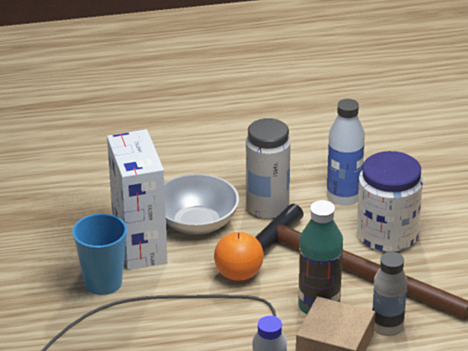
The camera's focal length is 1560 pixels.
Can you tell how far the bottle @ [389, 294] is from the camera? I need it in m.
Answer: 1.98
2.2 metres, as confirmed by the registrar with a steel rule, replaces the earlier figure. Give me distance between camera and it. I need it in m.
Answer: 2.2
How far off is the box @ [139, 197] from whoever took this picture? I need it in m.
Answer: 2.3
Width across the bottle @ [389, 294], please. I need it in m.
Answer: 0.05
